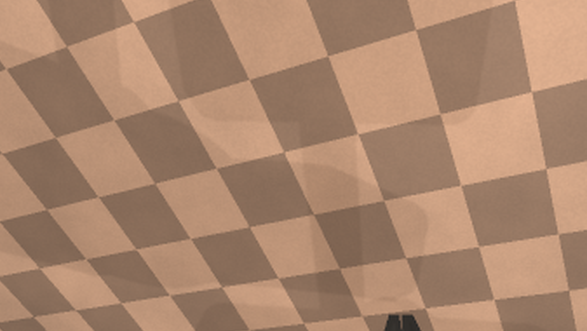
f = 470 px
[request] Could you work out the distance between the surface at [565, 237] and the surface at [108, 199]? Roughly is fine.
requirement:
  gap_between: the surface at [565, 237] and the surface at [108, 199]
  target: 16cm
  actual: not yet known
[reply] 15cm
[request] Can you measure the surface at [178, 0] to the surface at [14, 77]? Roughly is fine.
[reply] 6cm
